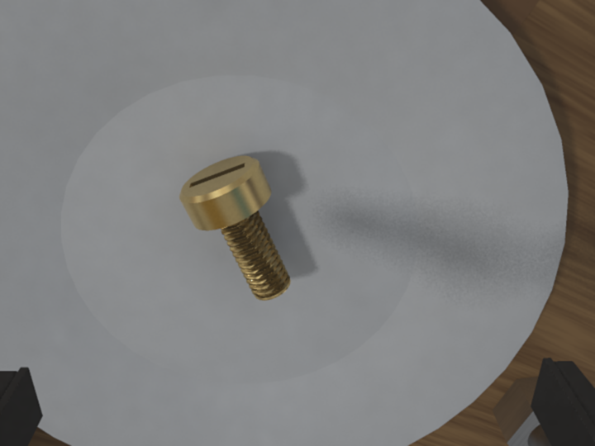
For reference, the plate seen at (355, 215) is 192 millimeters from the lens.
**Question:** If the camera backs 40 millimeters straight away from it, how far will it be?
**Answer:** 232 millimeters

